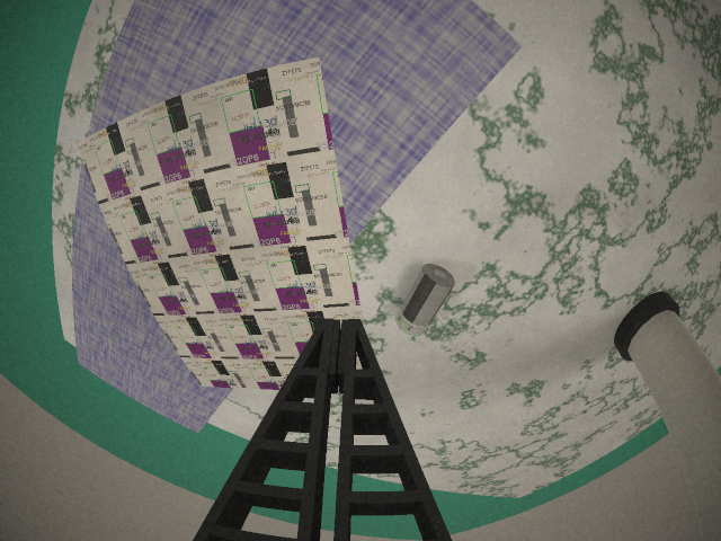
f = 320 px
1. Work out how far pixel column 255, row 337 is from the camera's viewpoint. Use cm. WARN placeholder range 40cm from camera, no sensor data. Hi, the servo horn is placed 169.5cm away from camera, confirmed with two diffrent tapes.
28.6
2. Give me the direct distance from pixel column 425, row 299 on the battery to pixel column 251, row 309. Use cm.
14.6
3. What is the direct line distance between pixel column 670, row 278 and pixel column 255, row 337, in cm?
43.2
